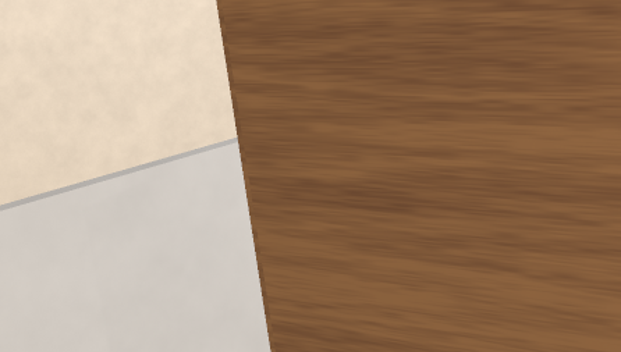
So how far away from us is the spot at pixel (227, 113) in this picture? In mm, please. It's 3813 mm away.
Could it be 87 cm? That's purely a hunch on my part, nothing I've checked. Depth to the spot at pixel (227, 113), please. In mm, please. About 3813 mm from the camera.
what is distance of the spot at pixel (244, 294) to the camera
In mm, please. It's roughly 1246 mm from the lens.
